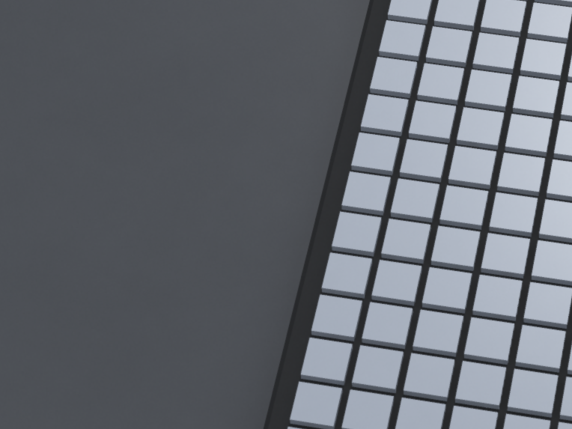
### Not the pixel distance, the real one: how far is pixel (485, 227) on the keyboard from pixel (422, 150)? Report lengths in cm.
4.2cm

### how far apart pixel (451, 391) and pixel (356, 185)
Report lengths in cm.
9.7cm

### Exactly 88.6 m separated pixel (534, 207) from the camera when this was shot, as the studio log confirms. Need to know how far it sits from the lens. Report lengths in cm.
About 88.6cm, going by the photo. Is 88.6 m a typo?

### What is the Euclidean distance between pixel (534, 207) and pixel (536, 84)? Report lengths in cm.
5.9cm

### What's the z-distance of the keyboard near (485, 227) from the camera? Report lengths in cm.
88.6cm

